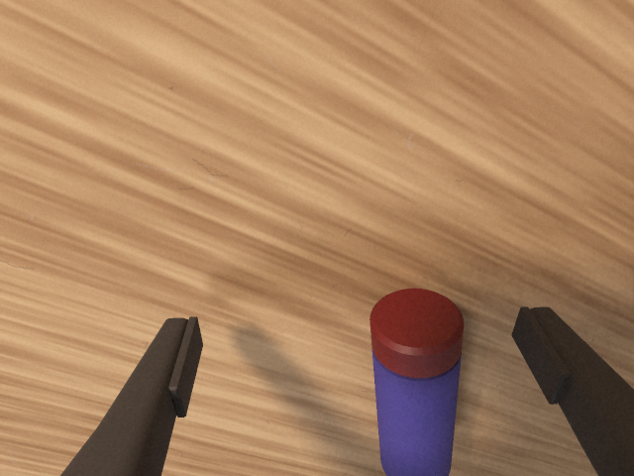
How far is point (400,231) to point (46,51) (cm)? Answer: 6.7
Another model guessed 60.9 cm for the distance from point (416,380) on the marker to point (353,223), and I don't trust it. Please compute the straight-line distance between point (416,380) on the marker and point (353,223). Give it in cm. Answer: 3.3
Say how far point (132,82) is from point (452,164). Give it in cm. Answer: 5.6
